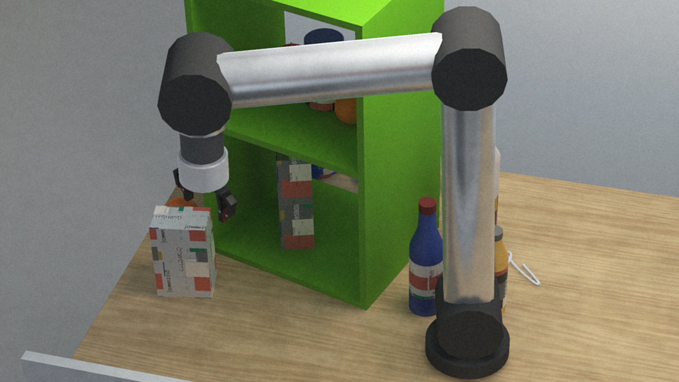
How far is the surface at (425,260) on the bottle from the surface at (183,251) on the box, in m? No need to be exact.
about 0.4 m

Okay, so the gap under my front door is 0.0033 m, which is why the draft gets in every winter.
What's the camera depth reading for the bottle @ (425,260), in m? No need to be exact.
about 2.5 m

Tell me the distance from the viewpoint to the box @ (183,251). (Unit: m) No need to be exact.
about 2.6 m

